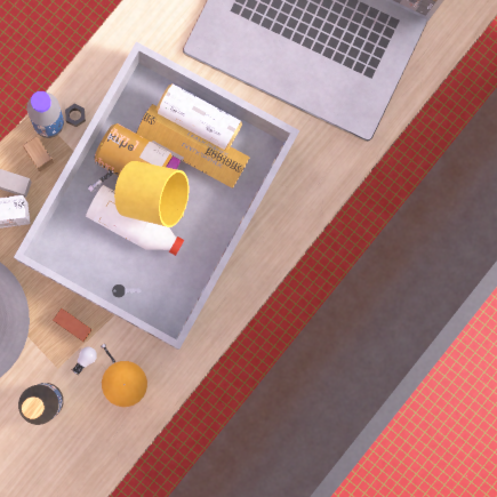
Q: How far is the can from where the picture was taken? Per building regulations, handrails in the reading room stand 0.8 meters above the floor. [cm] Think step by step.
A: Real span ≈ 13.1 cm
Edges: (162, 97), (234, 136)
Span in pixels = √((234 - 162)² + (136 - 97)²) = 82 px
Focal length ≈ 1050 px
Distance from the camera = focal length × real span / span in pixels = 1050 × 13.1 / 82 = 167.7 cm
